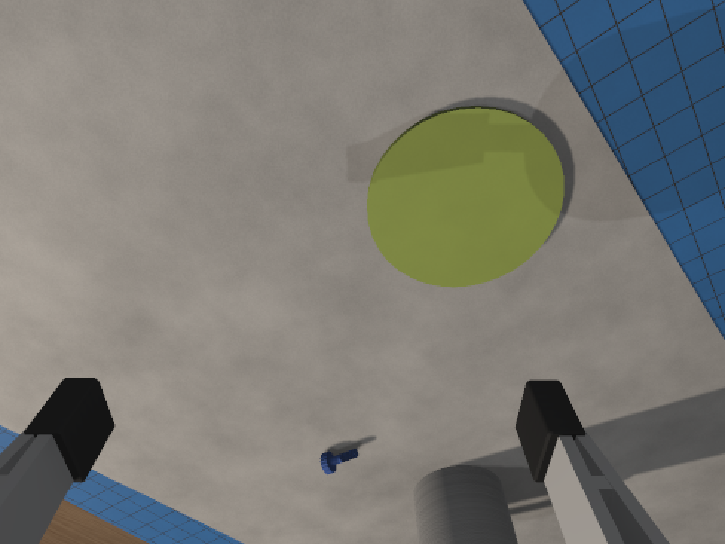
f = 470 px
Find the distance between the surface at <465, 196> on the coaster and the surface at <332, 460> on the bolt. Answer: Measured point to point, the surface at <465, 196> on the coaster and the surface at <332, 460> on the bolt are 20.7 centimeters apart.
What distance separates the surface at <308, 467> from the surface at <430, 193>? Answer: The distance from the surface at <308, 467> to the surface at <430, 193> is 22.8 centimeters.
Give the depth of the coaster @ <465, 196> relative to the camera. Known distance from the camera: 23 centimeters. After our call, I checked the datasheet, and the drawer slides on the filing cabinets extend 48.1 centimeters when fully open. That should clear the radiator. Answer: Seen from the camera, the coaster @ <465, 196> lies at a depth of 23 centimeters.
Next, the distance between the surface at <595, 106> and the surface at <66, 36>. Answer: The 3D distance between the surface at <595, 106> and the surface at <66, 36> comes to 22.6 centimeters.
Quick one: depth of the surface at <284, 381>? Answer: The camera sees the surface at <284, 381> at a depth of 30.5 centimeters.
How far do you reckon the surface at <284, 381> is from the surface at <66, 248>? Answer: A string stretched from the surface at <284, 381> to the surface at <66, 248> would measure 14.4 centimeters.
